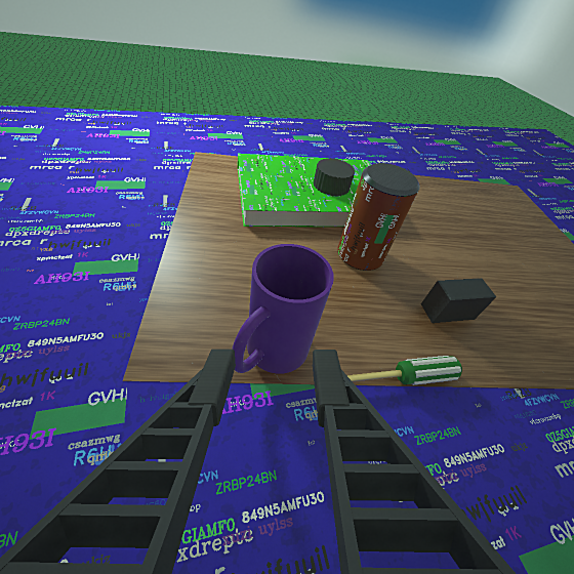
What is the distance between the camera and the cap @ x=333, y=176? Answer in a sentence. It's about 0.468 meters away.
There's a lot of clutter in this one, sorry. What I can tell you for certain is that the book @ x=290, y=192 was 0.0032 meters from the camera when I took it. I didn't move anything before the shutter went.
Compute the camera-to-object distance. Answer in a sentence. It looks closer to 0.483 meters, so I'd double-check that 0.0032 meters.
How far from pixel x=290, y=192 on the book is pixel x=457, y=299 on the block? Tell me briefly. About 0.274 meters apart.
